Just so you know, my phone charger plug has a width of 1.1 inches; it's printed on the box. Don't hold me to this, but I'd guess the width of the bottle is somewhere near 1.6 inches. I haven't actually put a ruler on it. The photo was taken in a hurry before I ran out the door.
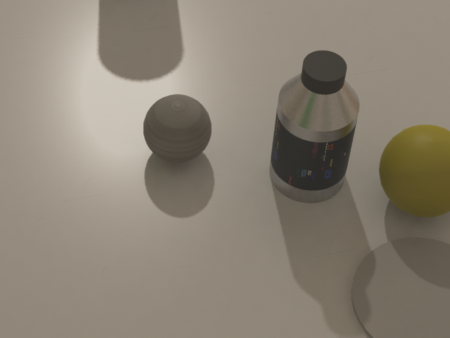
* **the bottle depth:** 29.5 inches
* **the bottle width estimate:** 2.2 inches
